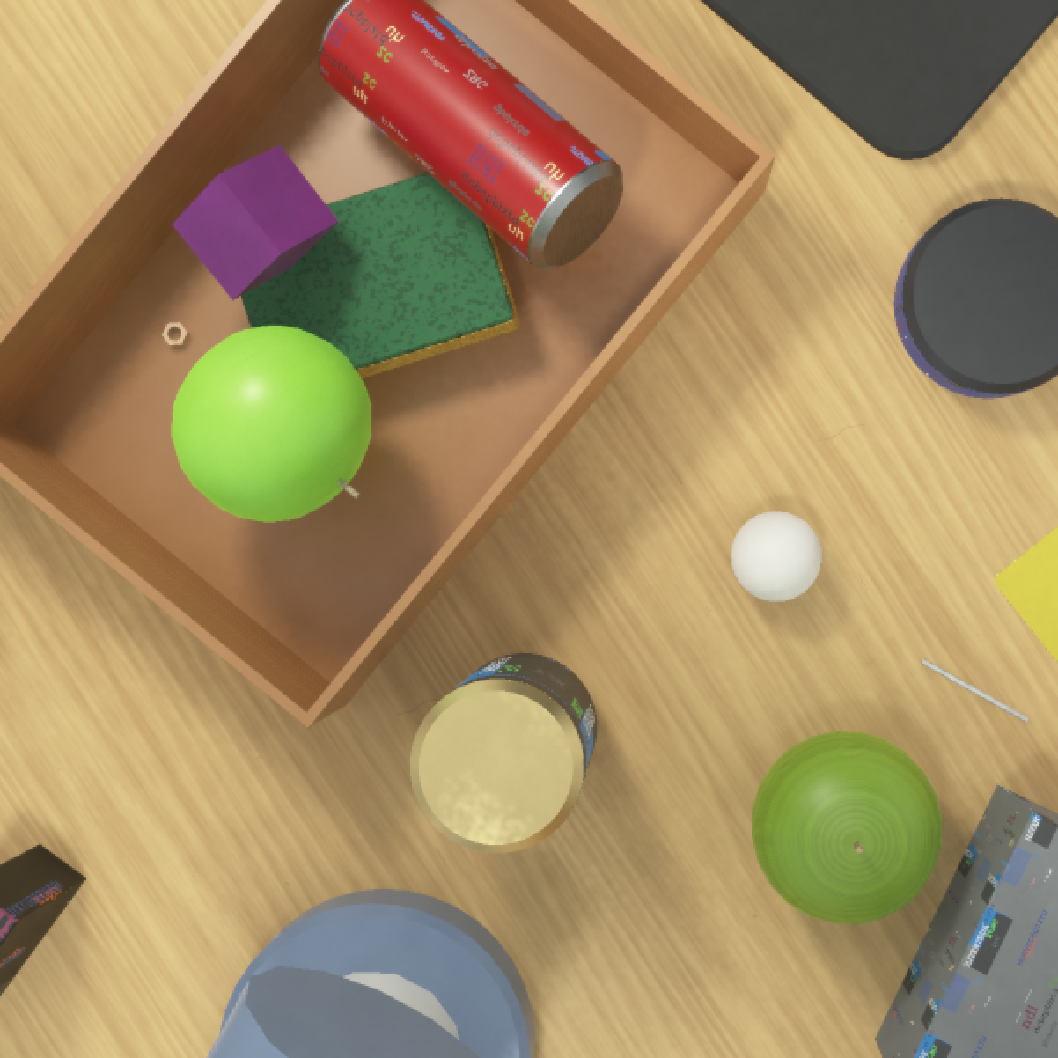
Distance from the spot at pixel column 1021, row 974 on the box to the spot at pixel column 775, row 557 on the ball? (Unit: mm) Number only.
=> 199
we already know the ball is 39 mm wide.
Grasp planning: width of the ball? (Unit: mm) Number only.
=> 39
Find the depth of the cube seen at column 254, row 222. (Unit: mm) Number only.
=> 627
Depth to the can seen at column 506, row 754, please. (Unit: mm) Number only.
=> 600
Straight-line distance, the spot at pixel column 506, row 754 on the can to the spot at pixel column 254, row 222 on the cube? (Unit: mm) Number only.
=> 232
